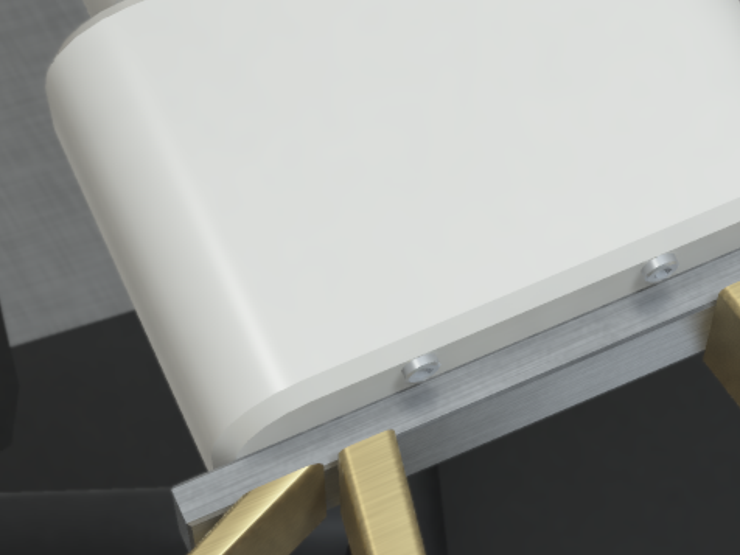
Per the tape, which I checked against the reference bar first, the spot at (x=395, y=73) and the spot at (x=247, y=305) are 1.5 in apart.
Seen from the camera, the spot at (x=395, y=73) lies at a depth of 17.7 in.
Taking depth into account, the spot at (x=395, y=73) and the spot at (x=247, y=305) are 1.5 in apart.
